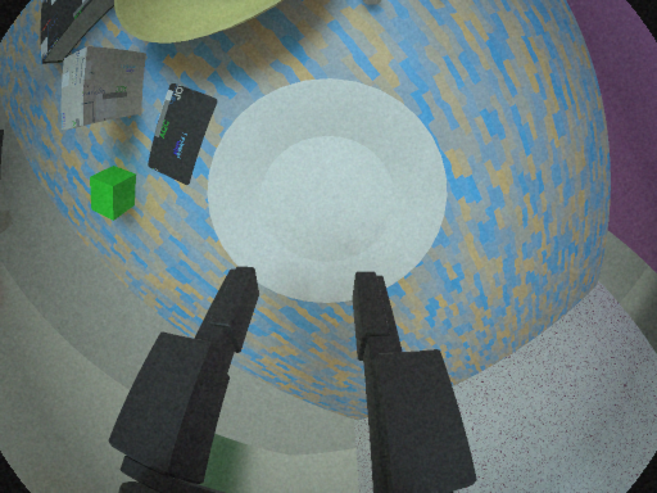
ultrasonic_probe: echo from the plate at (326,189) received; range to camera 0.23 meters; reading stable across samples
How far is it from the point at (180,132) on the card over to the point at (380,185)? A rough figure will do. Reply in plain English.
I get 0.21 meters.
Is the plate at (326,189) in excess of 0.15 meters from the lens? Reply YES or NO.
YES
